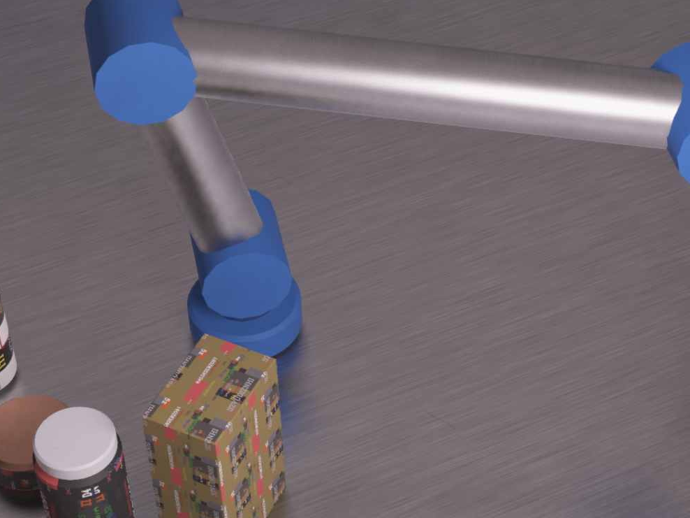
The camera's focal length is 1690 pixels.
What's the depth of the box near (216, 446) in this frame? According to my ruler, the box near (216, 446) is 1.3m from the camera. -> 1.3m
